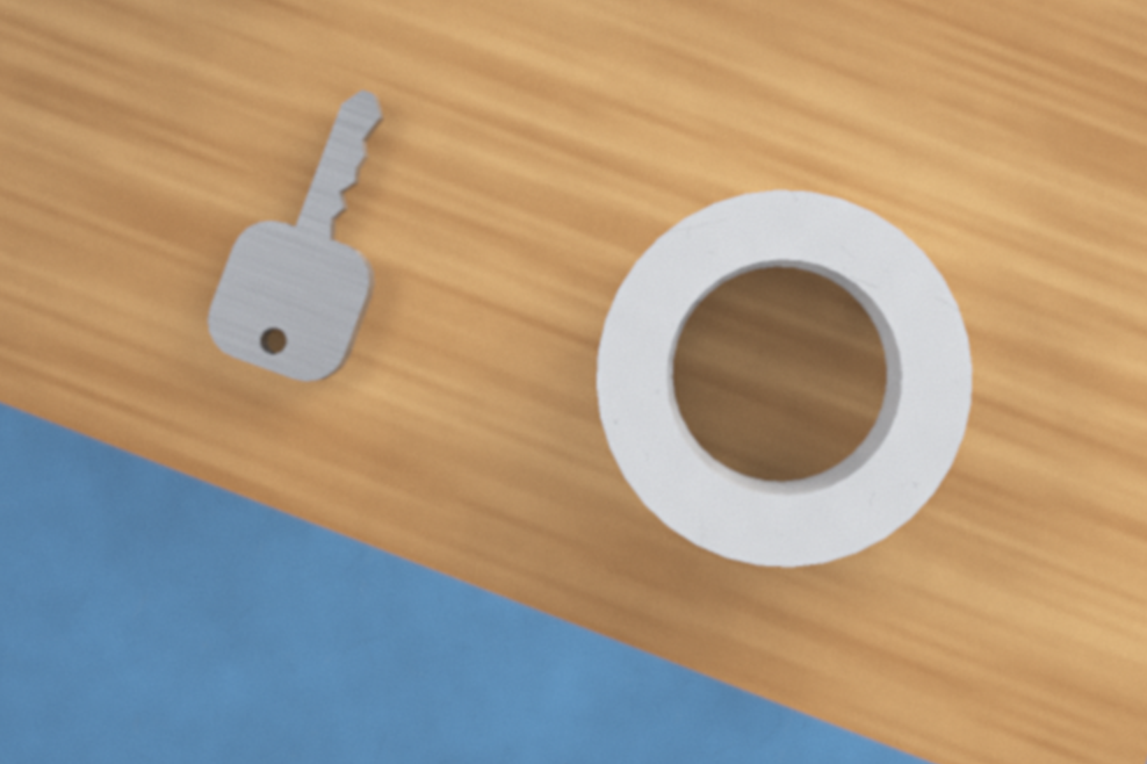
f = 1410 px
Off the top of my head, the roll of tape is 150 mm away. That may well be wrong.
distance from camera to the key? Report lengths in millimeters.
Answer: 207
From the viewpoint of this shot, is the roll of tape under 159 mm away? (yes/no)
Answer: No.
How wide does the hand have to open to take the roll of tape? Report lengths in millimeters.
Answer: 50
